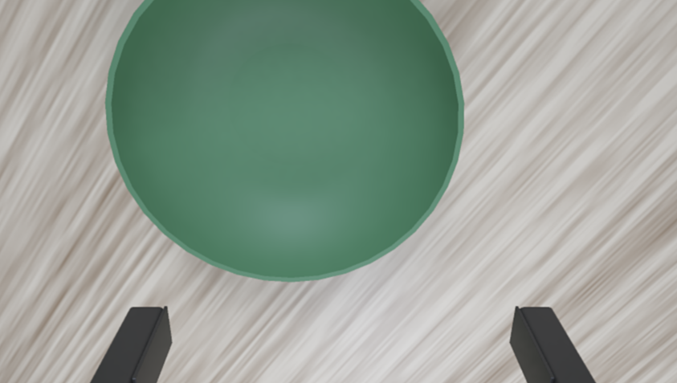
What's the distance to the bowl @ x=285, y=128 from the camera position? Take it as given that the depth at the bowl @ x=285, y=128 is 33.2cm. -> The bowl @ x=285, y=128 is at a depth of 33.2cm.
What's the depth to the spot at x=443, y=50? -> Seen from the camera, the spot at x=443, y=50 lies at a depth of 27.2cm.
